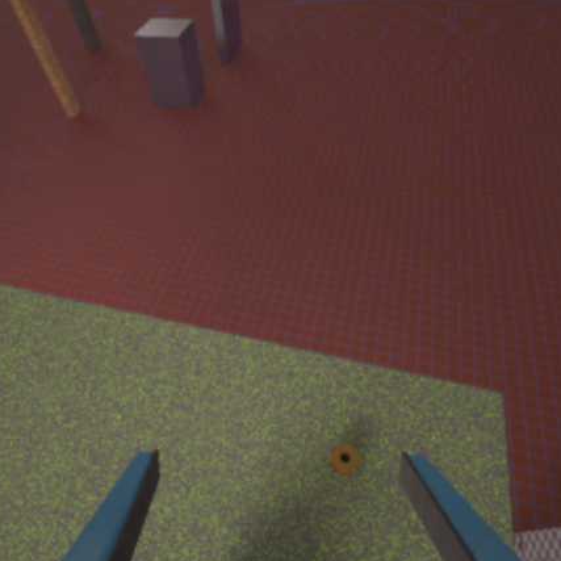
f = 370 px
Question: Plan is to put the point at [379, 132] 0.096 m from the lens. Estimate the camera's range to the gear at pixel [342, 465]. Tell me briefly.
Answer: The gear at pixel [342, 465] sits 0.313 m from the camera.

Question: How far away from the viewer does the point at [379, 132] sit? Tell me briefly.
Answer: The camera is separated from the point at [379, 132] by 1.946 m.

